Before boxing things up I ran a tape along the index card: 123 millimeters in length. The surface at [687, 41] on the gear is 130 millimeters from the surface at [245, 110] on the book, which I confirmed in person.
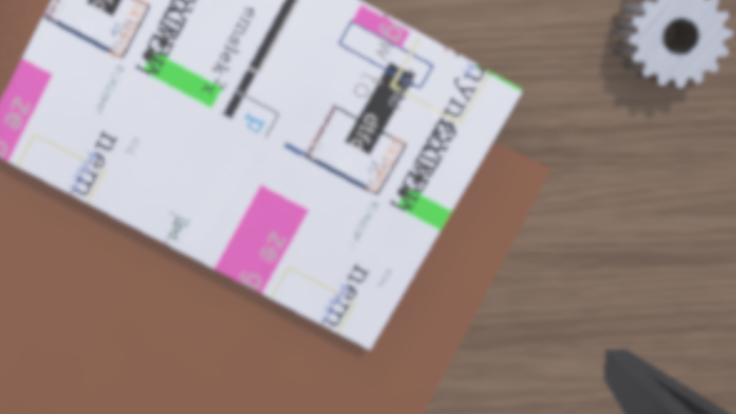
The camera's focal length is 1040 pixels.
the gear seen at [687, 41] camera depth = 308 millimeters
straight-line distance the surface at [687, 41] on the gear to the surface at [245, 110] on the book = 130 millimeters
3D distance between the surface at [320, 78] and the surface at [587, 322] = 116 millimeters
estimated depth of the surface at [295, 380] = 333 millimeters
